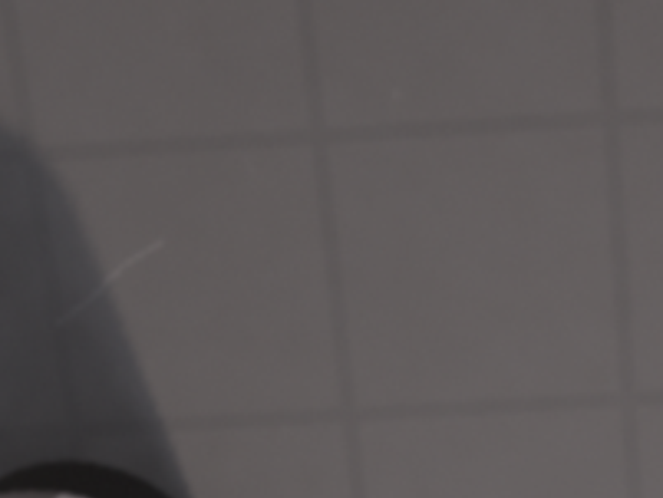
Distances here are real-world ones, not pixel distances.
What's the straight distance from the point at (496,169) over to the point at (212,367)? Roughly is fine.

2 inches.

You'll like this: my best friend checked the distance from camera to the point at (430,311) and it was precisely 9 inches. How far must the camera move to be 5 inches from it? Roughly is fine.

4 inches.

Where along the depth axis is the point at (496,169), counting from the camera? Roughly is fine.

9 inches.

